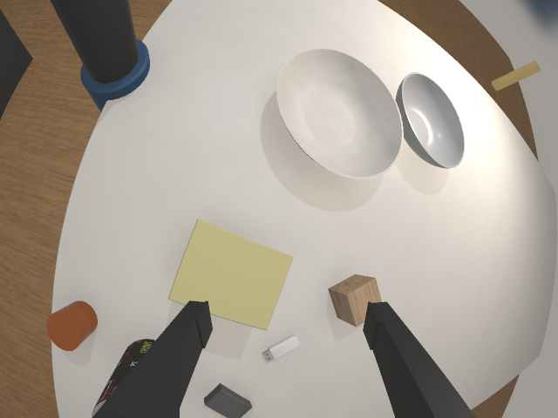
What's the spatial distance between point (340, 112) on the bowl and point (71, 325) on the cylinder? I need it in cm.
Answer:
Around 39.7 cm, point to point.
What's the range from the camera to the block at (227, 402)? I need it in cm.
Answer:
Around 22.1 cm.
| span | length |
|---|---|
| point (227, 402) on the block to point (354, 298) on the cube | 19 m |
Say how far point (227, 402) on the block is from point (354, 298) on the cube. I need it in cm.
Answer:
About 18.8 cm, going by the photo. Is 19 m a typo?
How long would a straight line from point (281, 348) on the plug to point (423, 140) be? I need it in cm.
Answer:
It's about 39.1 cm.
